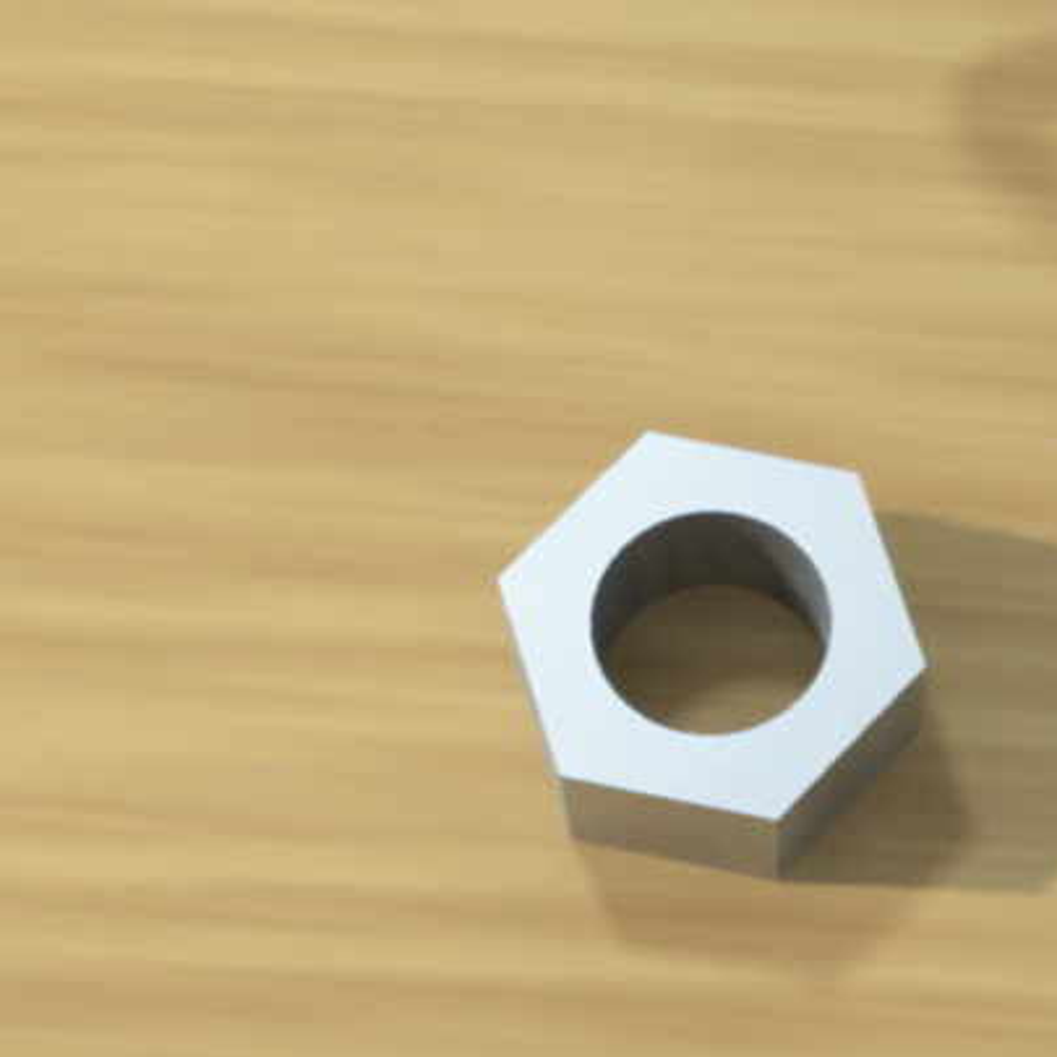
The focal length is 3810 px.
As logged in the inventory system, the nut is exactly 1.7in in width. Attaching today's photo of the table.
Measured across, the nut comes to 1.7in.
